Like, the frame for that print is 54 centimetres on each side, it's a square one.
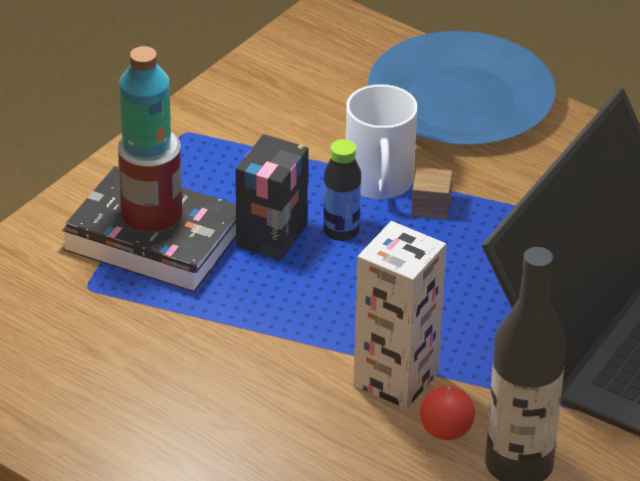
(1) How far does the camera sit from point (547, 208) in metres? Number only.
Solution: 2.88
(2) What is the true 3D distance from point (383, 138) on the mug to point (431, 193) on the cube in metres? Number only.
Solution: 0.09
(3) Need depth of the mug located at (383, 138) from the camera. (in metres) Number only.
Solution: 3.09
